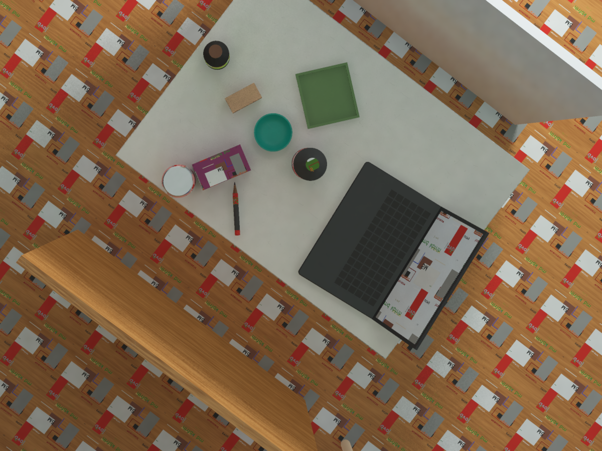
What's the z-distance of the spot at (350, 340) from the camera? 4.83 m.
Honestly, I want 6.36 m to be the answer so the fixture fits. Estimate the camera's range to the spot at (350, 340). 4.83 m.
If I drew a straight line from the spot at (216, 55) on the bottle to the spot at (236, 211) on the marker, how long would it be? 0.42 m.
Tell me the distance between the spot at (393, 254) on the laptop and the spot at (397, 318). 0.16 m.
